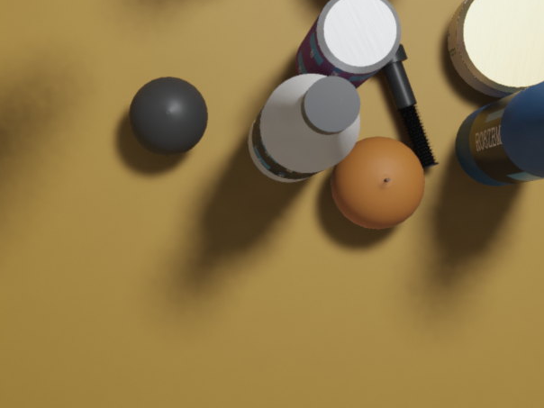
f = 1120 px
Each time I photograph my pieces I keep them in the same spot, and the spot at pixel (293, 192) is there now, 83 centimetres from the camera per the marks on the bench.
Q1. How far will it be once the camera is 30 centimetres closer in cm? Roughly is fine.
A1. 53 centimetres

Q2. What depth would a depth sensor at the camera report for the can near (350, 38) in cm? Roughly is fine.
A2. roughly 70 centimetres

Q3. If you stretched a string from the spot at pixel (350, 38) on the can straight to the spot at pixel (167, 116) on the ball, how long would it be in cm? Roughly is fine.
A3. roughly 14 centimetres

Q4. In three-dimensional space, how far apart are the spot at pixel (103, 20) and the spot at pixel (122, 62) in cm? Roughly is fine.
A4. roughly 3 centimetres

